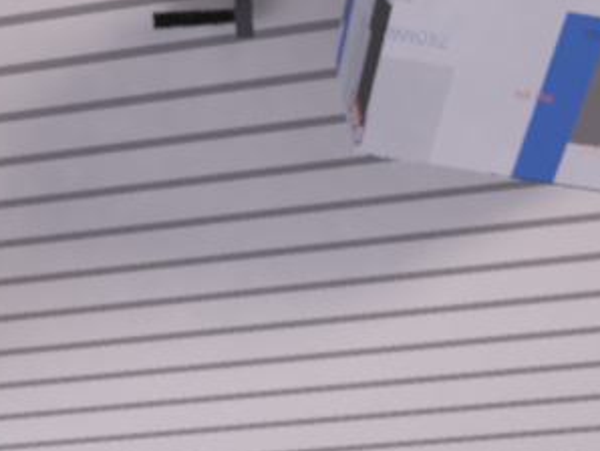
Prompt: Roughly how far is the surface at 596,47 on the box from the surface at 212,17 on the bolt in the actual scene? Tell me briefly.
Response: Approximately 12.4cm.

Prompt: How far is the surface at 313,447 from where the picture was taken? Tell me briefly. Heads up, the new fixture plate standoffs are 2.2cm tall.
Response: Maybe 40.2cm.

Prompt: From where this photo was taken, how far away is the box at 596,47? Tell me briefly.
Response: Close to 23.6cm.

